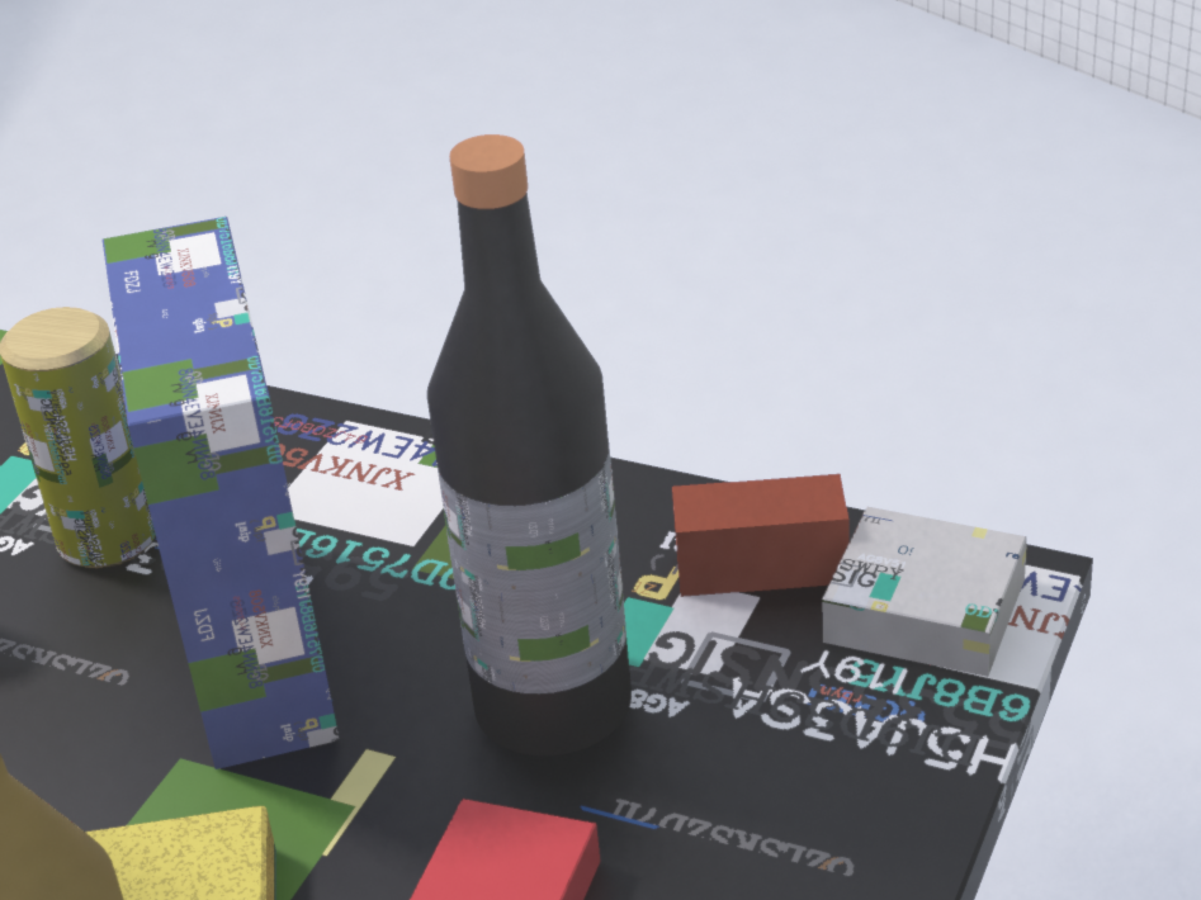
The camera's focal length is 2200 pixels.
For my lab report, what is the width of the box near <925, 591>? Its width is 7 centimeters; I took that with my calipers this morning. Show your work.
Physical span ≈ 7.0 cm (given)
There's nothing to calculate: the width is 7.0 cm.
